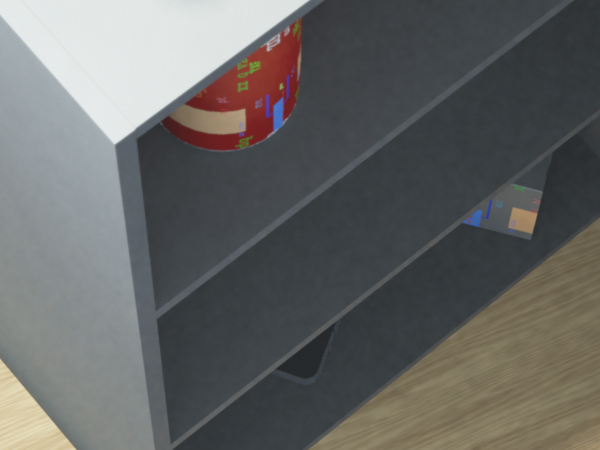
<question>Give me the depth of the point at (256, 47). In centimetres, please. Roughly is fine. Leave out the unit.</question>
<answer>102</answer>
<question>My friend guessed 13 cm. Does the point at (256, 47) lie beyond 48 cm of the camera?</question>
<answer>Yep.</answer>
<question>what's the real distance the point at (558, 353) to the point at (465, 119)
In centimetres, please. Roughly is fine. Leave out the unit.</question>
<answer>24</answer>
